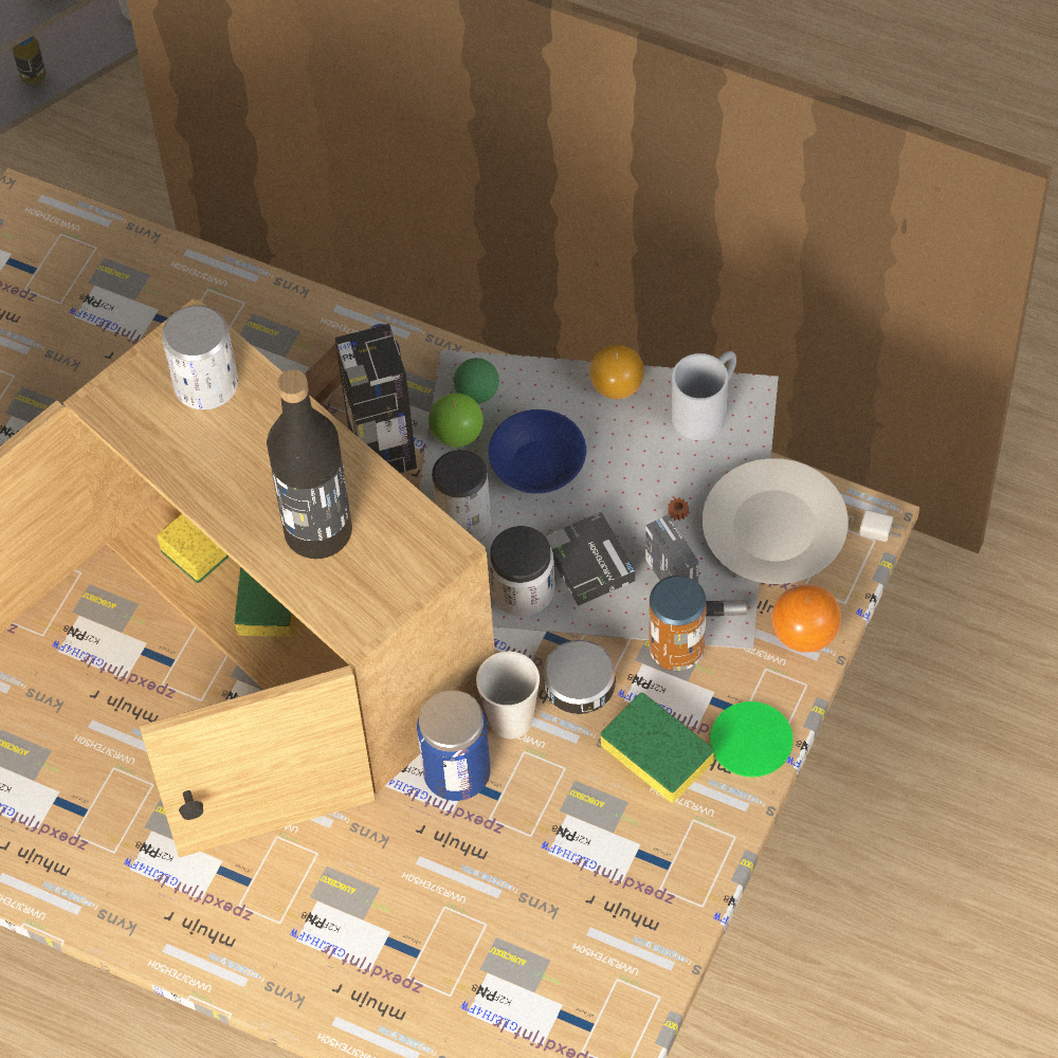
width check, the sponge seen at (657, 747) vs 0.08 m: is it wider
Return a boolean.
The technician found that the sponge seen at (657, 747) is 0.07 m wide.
false
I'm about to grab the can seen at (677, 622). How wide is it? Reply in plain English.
The true width of the can seen at (677, 622) is 0.06 m.
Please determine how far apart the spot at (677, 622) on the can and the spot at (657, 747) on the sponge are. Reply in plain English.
Going straight from the spot at (677, 622) on the can to the spot at (657, 747) on the sponge covers 0.13 m.
